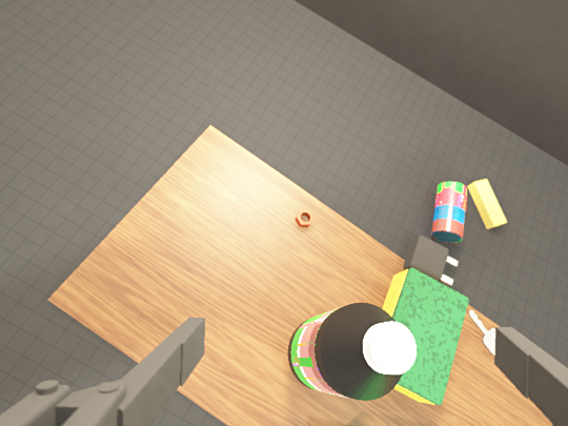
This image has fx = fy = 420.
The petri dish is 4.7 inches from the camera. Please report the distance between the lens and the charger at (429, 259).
17 inches
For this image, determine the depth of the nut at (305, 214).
17.4 inches
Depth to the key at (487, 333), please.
17.3 inches
